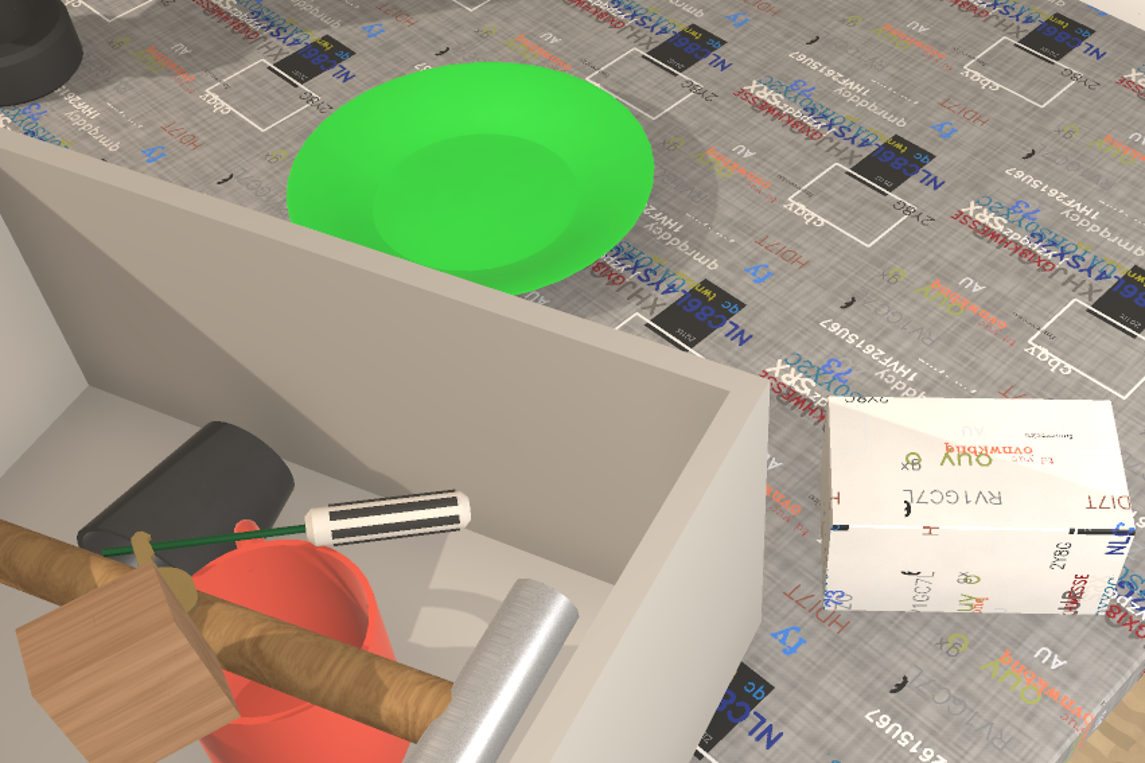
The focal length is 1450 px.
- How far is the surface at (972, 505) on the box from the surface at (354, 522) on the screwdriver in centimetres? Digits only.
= 26.7
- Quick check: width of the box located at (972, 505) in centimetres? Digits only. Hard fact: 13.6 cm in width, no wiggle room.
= 13.6
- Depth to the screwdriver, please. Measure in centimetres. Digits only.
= 59.6
